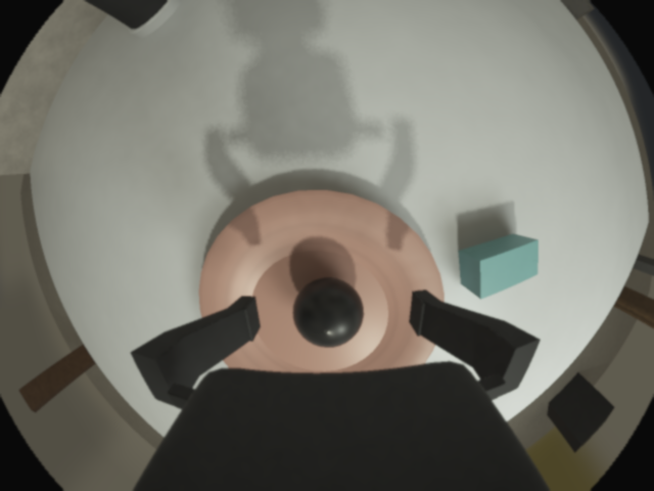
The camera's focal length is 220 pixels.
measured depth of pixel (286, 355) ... 19.2 cm
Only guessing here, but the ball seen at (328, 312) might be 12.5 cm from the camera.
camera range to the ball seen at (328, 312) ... 12.8 cm
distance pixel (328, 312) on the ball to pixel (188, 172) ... 17 cm
